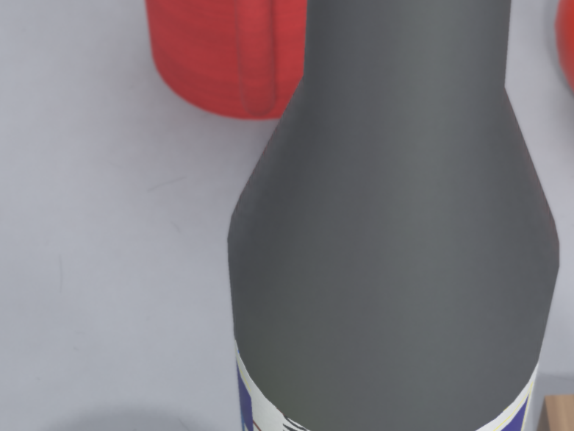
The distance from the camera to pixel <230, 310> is 41.7 cm.
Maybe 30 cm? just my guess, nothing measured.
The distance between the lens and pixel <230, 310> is 41.7 cm.
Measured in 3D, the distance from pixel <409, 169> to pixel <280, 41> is 22.7 cm.
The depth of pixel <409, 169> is 21.7 cm.
